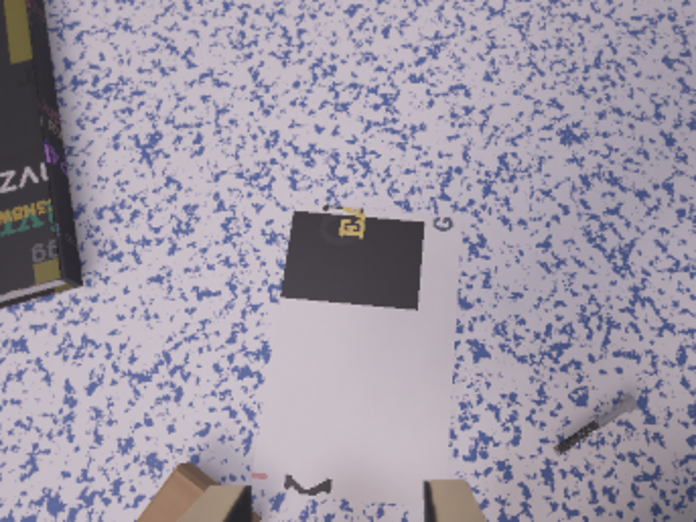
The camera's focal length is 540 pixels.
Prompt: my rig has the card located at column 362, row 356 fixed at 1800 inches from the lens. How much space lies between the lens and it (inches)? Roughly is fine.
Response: 1800 inches can't be right. It looks like about 6 inches.

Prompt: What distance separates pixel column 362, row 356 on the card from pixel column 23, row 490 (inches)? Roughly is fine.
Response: Roughly 4 inches

